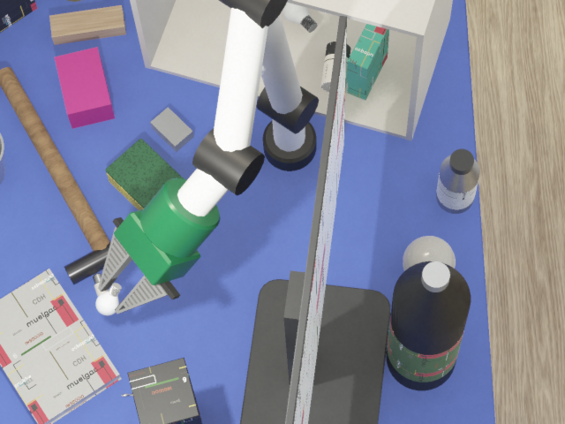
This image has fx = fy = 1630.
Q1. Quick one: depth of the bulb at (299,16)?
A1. roughly 7.2 ft

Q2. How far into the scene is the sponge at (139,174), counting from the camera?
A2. roughly 6.9 ft

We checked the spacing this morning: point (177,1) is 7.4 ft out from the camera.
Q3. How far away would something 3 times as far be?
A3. 22.2 ft

